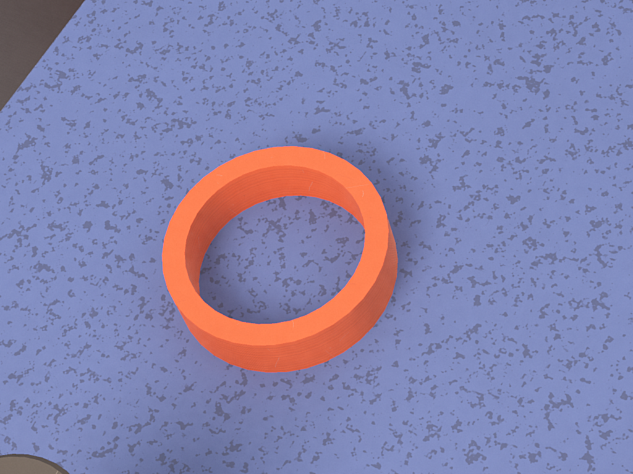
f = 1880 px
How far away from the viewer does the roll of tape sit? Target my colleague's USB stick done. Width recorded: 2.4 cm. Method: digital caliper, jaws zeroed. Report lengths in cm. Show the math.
Real size ≈ 9.3 cm
Endpoints: (179, 310), (384, 208)
Apparent size = √((384 − 179)² + (310 − 208)²) = 229 px
Depth = focal length × real size / apparent size = 1880 × 9.3 / 229 = 76.3 cm
